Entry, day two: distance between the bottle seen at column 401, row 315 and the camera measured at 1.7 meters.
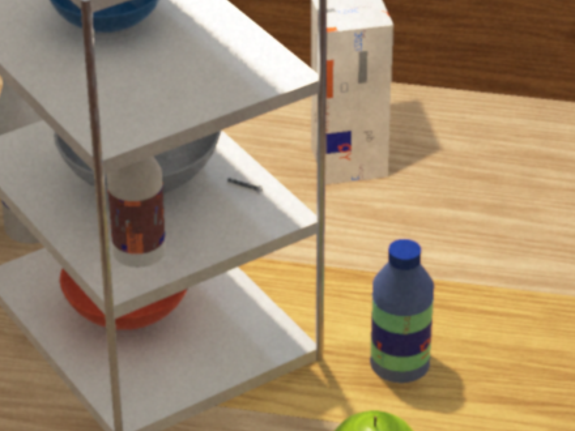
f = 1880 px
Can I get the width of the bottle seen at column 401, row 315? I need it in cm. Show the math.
Distance = 170.0 cm (given)
Endpoints: (371, 309), (431, 311)
Size in the image = √((431 − 371)² + (311 − 309)²) = 60 px
Physical size = distance × size in the image ÷ focal length = 170.0 × 60 ÷ 1880 = 5.4 cm
